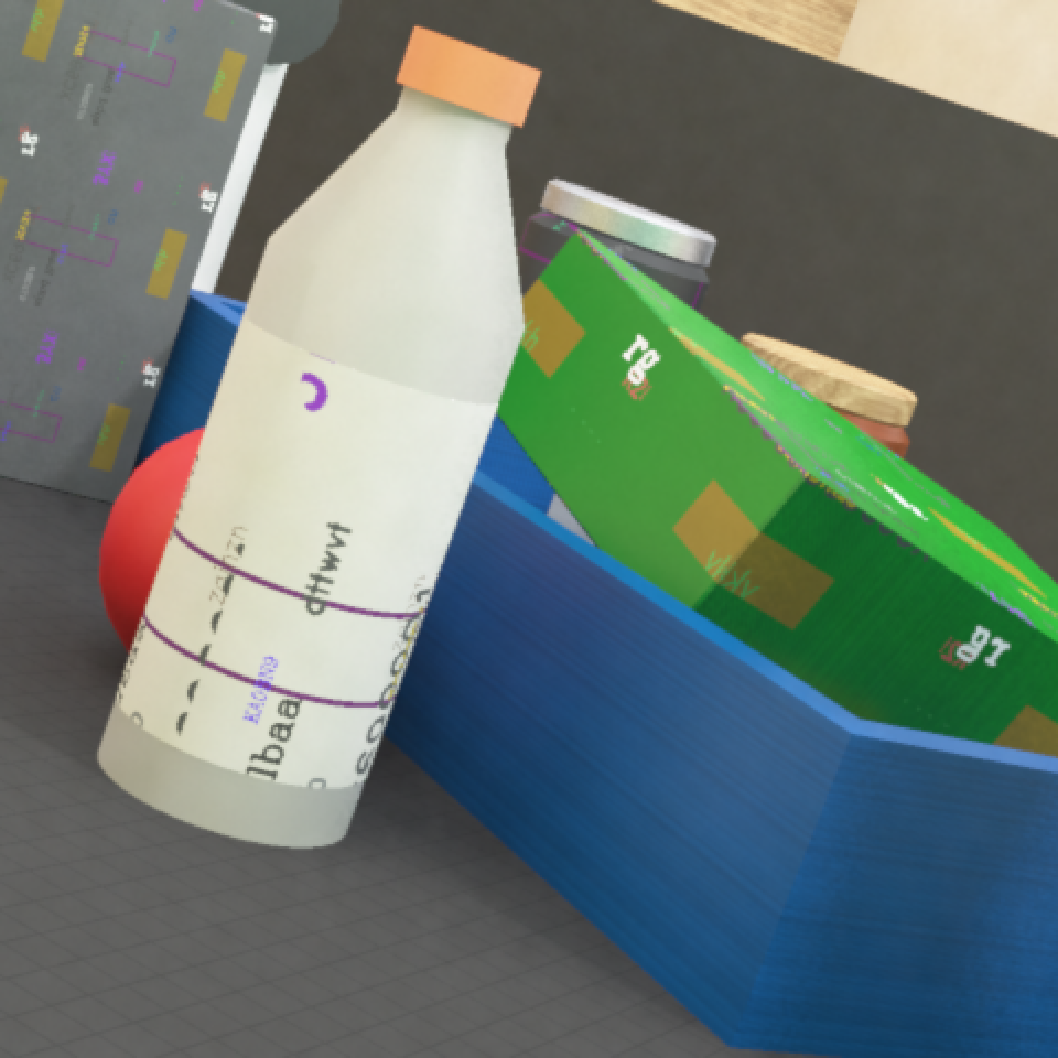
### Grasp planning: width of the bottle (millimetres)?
roughly 60 millimeters

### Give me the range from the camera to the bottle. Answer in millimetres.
Roughly 527 millimeters from the viewpoint.

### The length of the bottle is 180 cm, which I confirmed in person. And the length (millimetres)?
I think there's been a mix-up: it looks like 184 millimeters, not 180 cm.

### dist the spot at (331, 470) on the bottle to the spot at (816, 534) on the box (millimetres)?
About 151 millimeters, straight-line.

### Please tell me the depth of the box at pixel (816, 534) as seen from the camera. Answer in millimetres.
Somewhere near 622 millimeters.

